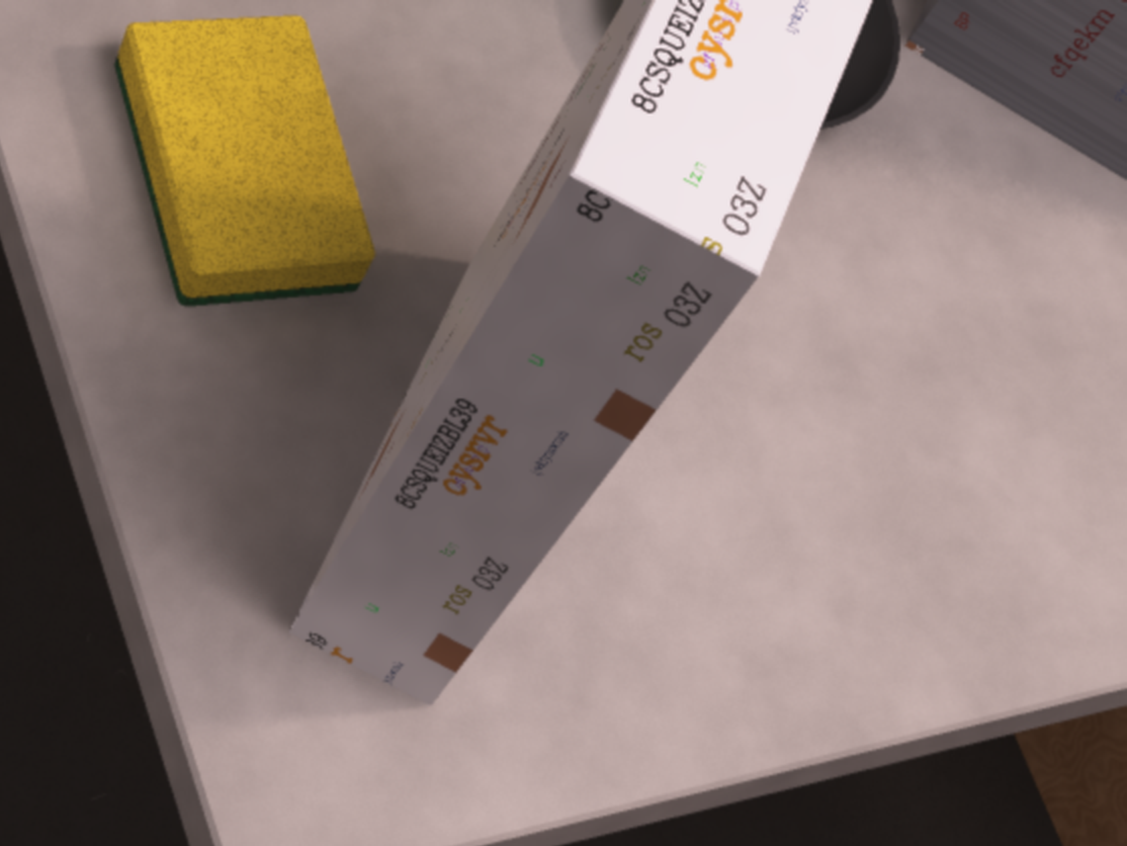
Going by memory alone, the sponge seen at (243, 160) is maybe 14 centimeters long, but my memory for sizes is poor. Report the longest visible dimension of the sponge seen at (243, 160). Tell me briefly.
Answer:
Roughly 11.5 centimeters at its longest.
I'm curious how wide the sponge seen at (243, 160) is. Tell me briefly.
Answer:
Somewhere near 7.7 centimeters.
